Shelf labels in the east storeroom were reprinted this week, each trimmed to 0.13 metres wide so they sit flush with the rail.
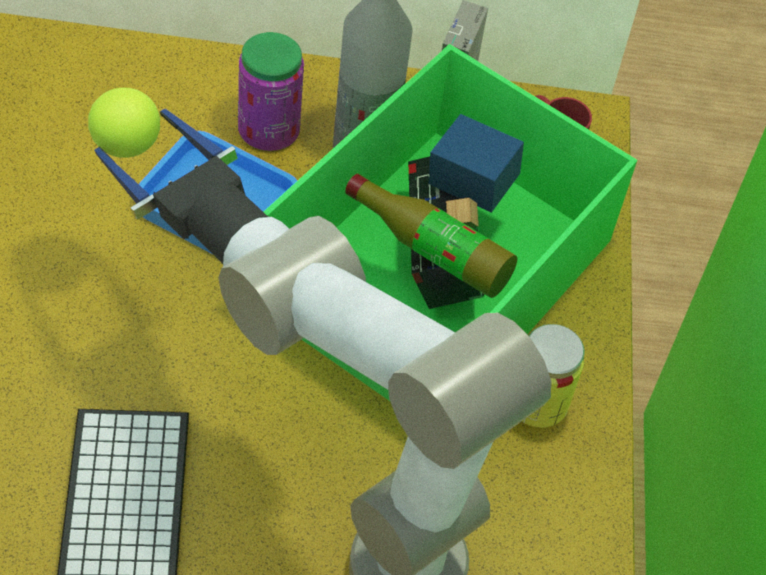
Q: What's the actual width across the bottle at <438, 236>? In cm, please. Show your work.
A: Depth ≈ 187.4 cm
Opposite edges: (416, 251), (441, 210)
Size in pixels = √((441 - 416)² + (251 - 210)²) = 48 px
Focal length ≈ 1540 px
Physical size = depth × size in pixels / focal length = 187.4 × 48 / 1540 = 5.8 cm
